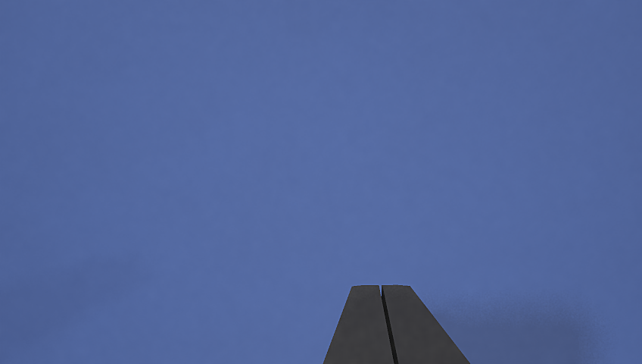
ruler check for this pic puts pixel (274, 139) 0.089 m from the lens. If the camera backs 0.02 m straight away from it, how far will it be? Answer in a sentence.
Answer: Going by the figure you gave, it's 0.109 m.
